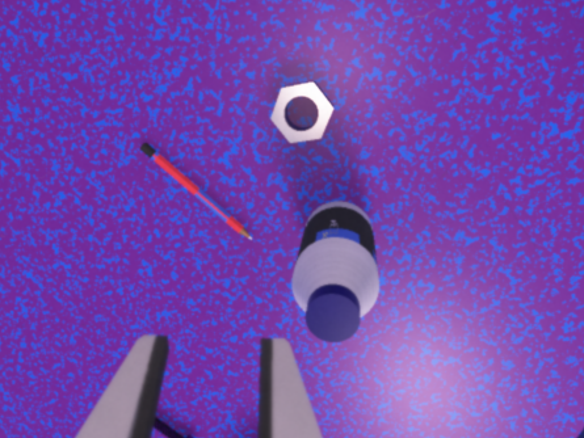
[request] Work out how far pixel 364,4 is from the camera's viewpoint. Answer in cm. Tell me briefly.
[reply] Somewhere near 36.7 cm.
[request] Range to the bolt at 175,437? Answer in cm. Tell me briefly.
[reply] Looks like 48.5 cm.
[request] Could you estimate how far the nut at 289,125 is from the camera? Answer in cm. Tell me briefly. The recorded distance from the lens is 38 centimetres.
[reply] It's 38 cm.
